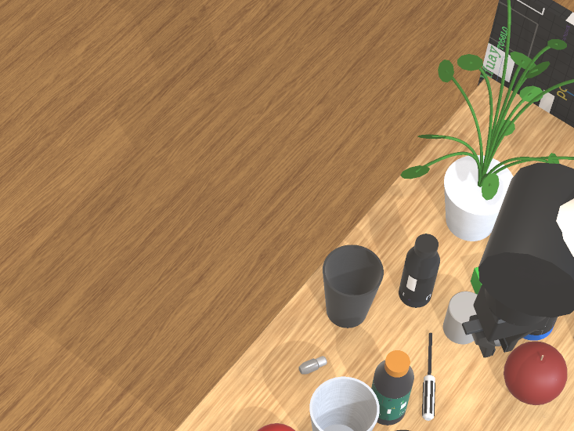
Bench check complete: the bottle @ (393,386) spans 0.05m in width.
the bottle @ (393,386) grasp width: 0.05m
